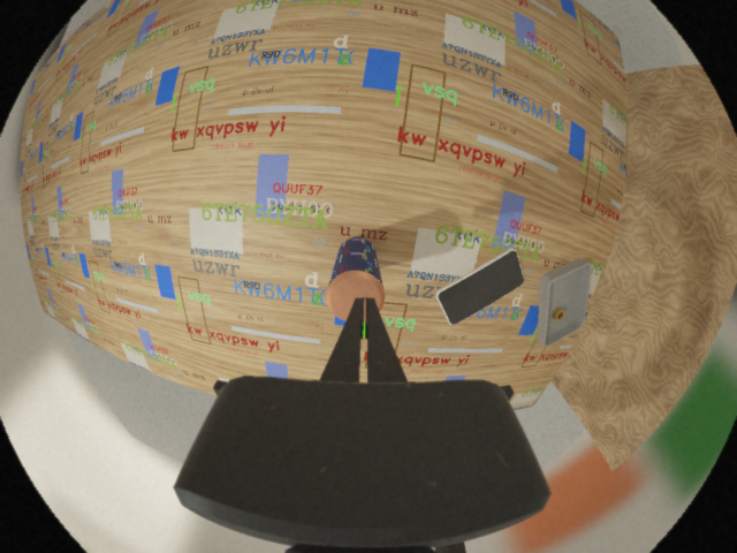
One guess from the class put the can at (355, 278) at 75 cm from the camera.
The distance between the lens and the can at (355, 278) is 20.8 cm.
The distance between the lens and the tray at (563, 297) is 38.1 cm.
